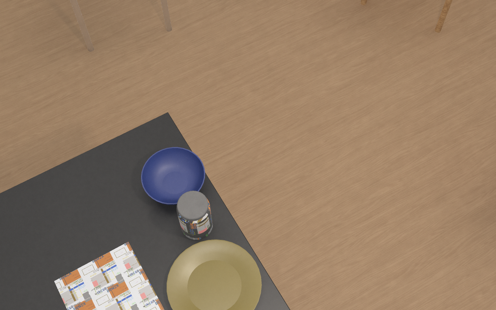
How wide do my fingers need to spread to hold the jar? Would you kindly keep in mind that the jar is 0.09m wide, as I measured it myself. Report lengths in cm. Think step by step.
Actual size = 9.0 cm (your figure)
So the width is 9.0 cm.
